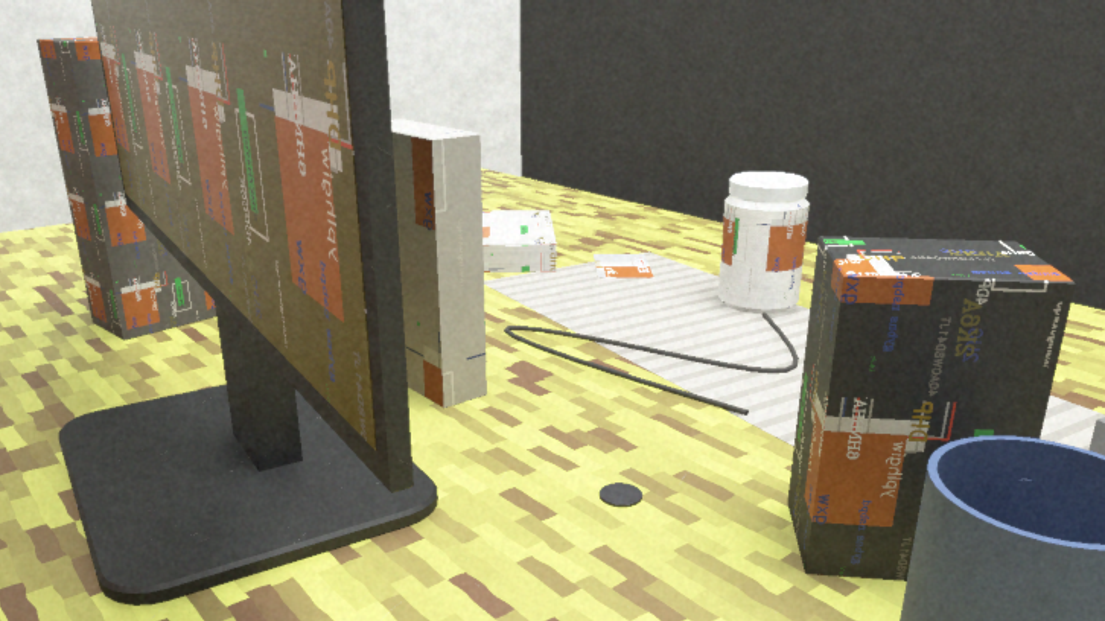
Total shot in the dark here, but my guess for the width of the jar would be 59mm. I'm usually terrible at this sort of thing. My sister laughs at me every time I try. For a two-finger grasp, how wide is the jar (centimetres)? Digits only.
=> 6.7
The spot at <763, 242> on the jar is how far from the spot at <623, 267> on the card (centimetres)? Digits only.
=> 19
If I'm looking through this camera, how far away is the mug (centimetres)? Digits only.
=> 28.2
